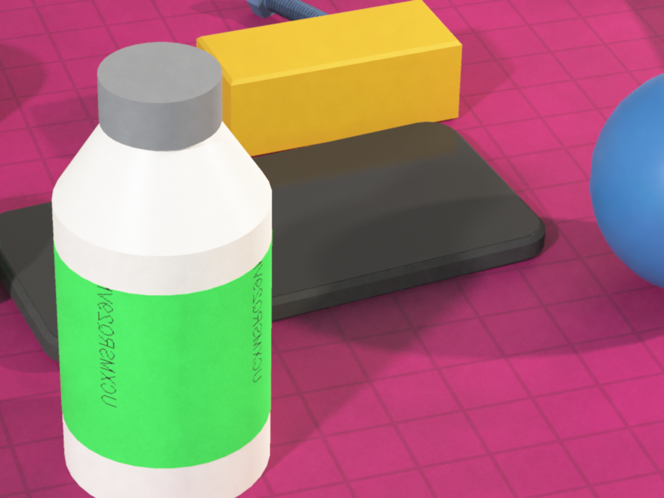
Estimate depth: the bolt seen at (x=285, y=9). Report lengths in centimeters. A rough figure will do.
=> 85
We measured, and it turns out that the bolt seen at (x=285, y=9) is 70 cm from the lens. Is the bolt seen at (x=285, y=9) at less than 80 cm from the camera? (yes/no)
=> yes
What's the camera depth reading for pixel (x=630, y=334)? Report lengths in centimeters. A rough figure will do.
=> 58
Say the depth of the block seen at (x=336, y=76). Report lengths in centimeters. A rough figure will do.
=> 64
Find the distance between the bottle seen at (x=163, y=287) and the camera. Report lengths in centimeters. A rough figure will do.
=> 49
